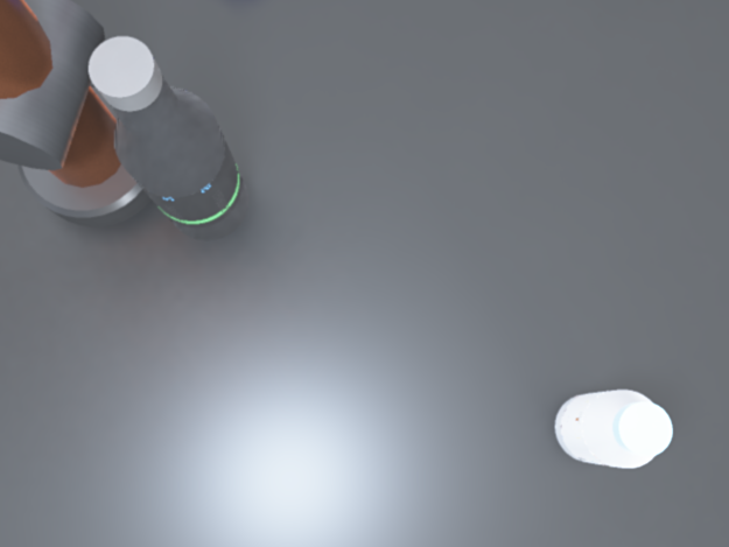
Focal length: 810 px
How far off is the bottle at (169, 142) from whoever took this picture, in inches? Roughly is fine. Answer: About 17 inches.
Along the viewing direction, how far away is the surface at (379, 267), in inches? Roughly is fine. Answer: About 23 inches.
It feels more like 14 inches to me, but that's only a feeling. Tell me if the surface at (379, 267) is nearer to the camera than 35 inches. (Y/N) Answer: Y.
